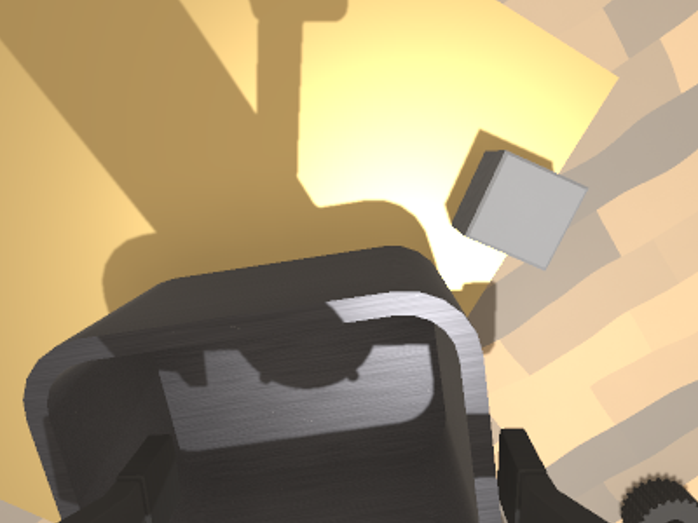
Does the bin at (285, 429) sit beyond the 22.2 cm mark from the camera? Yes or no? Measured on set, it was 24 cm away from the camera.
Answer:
yes
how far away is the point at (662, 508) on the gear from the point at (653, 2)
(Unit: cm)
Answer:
~22.7 cm
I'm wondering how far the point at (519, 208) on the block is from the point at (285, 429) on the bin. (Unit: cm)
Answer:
~15.1 cm
